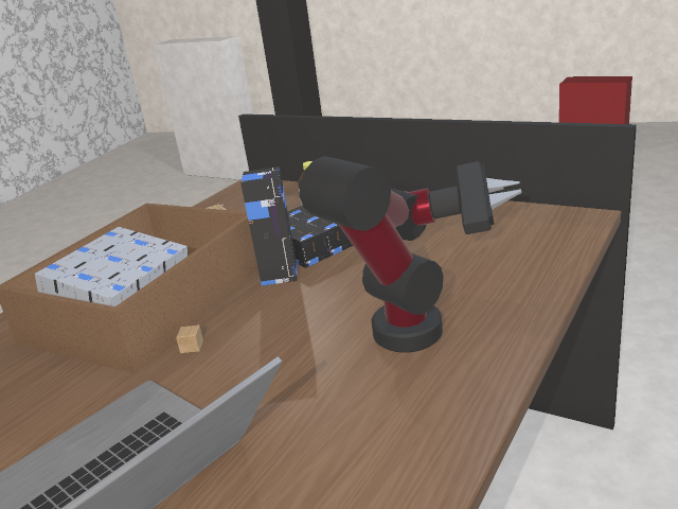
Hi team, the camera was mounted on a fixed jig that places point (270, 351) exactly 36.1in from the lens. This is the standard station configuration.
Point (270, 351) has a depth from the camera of 36.1in.
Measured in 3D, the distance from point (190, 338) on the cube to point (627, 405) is 41.6in.
